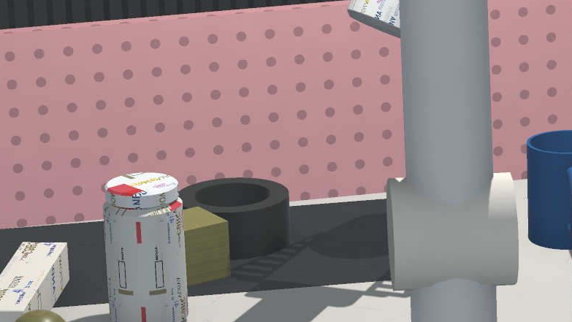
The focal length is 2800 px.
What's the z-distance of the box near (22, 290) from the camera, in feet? 8.3
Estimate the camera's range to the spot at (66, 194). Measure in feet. 10.4
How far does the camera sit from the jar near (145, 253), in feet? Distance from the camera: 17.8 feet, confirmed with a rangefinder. 17.8
